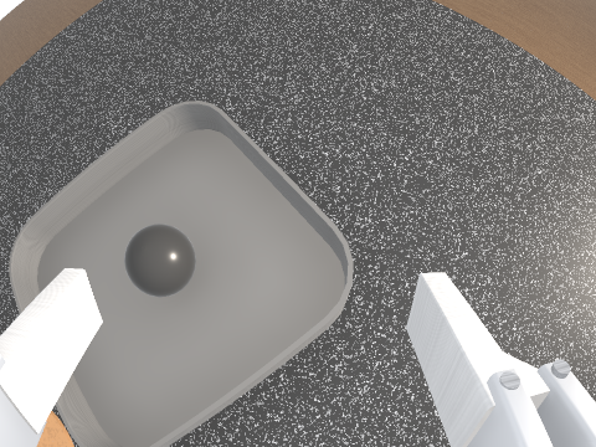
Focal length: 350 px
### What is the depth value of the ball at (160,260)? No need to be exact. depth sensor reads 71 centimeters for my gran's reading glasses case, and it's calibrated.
Around 17 centimeters.

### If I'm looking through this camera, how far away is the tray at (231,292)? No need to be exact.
It's roughly 20 centimeters from the lens.

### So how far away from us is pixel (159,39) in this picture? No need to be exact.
It's 32 centimeters away.

